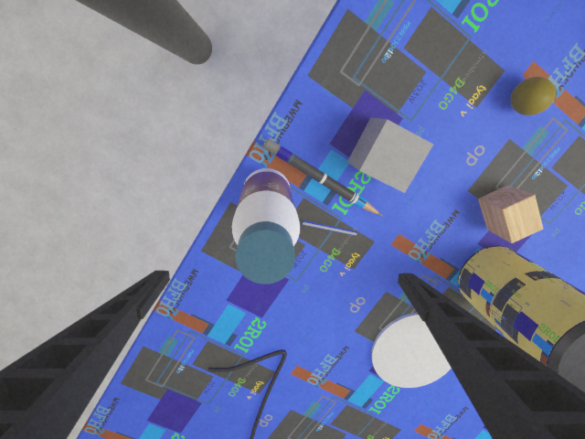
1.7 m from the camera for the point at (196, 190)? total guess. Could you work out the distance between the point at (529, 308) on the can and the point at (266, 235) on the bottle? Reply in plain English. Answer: The 3D distance between the point at (529, 308) on the can and the point at (266, 235) on the bottle comes to 0.217 m.
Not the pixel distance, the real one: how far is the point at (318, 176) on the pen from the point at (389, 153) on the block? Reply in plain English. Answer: The point at (318, 176) on the pen and the point at (389, 153) on the block are 0.063 m apart.
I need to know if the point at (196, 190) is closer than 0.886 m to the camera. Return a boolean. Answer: false
